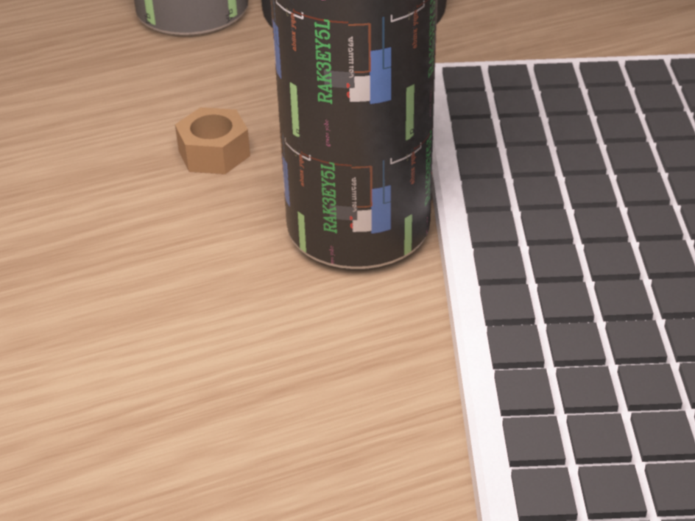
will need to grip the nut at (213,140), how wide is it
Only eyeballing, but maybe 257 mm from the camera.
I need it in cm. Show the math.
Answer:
Depth ≈ 47.4 cm
Edges: (178, 144), (248, 137)
Apparent size = √((248 − 178)² + (144 − 137)²) = 70 px
Focal length ≈ 1210 px
Actual size = depth × apparent size ÷ focal length = 47.4 × 70 ÷ 1210 = 2.7 cm
